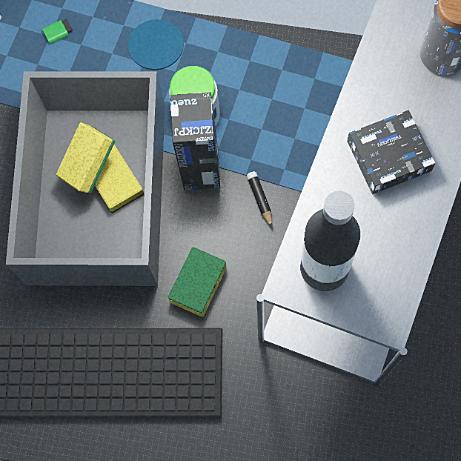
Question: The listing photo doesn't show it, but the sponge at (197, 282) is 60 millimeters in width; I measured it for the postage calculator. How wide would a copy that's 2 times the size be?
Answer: 120 millimeters

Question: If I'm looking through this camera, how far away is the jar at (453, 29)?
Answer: 1086 millimeters

